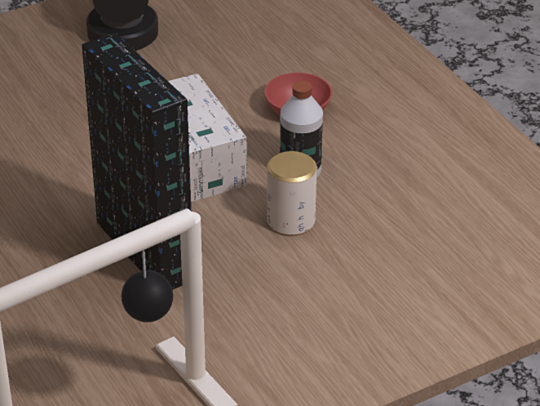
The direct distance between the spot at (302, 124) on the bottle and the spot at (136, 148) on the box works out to 0.3 meters.
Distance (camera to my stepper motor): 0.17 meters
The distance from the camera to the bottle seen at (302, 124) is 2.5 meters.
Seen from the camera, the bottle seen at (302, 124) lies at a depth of 2.5 meters.
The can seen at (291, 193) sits 2.4 meters from the camera.
